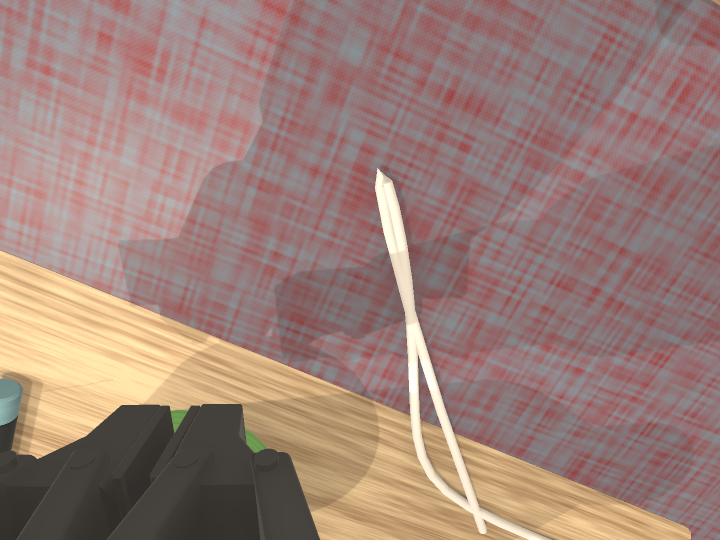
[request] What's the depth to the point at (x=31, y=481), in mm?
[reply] roughly 82 mm
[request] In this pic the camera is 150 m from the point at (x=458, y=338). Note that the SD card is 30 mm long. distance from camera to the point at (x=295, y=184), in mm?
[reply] roughly 133 mm
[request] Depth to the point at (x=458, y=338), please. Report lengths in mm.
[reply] 150 m can't be right. It looks like about 153 mm.
